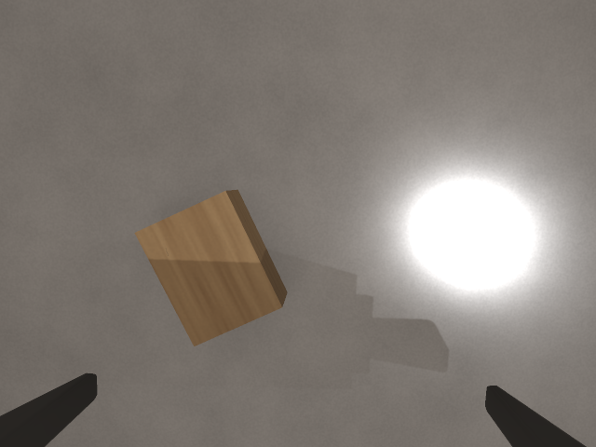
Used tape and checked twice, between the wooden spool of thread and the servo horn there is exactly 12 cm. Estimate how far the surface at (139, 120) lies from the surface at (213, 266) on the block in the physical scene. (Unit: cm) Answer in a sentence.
As the crow flies, the surface at (213, 266) on the block to the surface at (139, 120) is 5.1 cm.
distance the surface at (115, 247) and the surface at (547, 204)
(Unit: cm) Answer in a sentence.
As the crow flies, the surface at (115, 247) to the surface at (547, 204) is 13.6 cm.
